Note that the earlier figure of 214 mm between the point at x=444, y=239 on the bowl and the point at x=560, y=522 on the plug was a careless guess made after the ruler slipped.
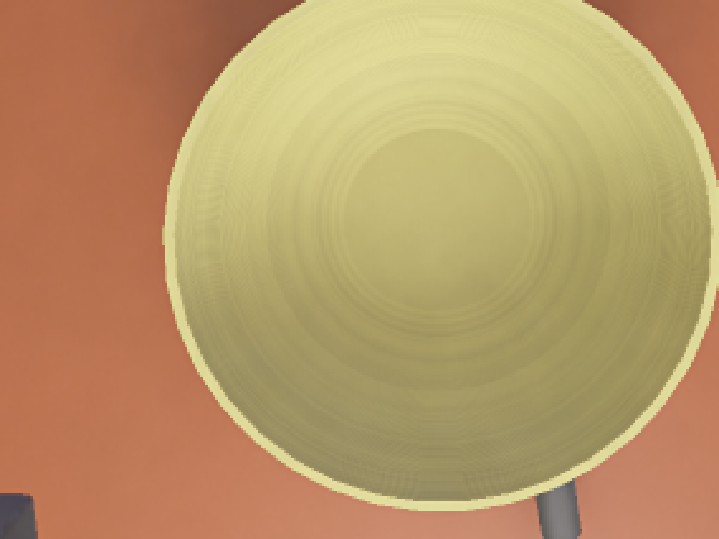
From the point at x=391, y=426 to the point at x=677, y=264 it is 104 mm.
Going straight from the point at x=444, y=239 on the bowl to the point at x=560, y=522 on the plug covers 109 mm.
